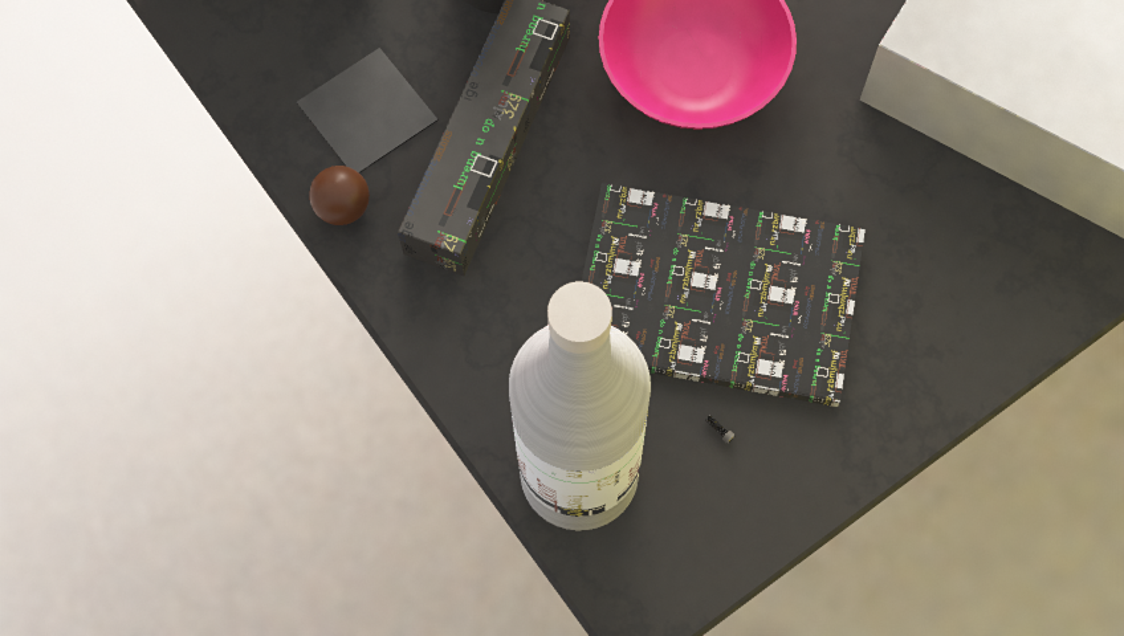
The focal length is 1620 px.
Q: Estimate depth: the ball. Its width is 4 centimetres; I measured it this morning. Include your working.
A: True size = 4.0 cm (given)
Opposite edges: (312, 182), (364, 208)
Apparent size = √((364 − 312)² + (208 − 182)²) = 58 px
Depth = focal length × true size ÷ apparent size = 1620 × 4.0 ÷ 58 = 111.7 cm
